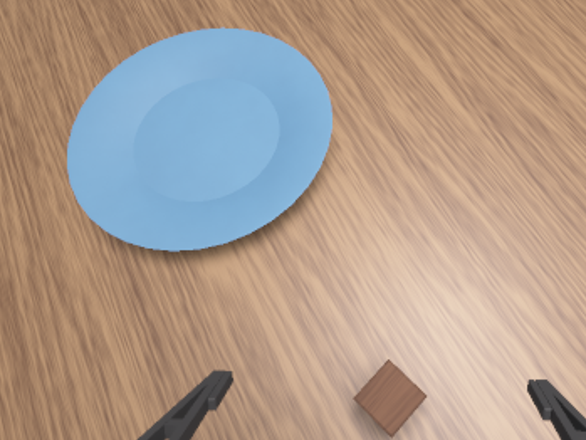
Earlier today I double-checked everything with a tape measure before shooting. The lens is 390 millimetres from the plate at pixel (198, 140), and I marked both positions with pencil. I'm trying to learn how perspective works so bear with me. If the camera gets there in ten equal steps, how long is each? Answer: 39 millimetres
